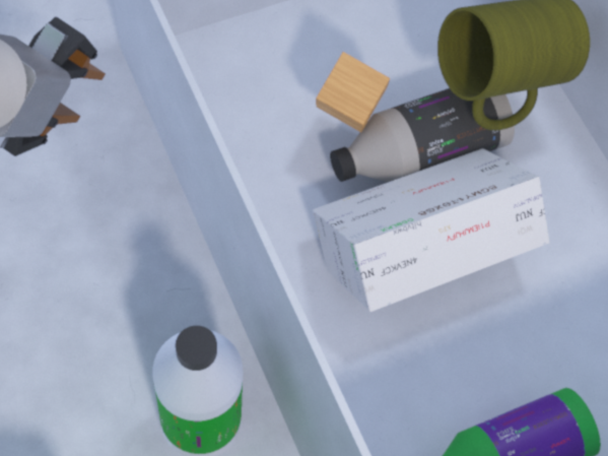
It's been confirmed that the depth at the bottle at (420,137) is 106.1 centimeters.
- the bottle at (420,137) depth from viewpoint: 106.1 centimeters
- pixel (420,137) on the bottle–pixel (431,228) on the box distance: 12.4 centimeters
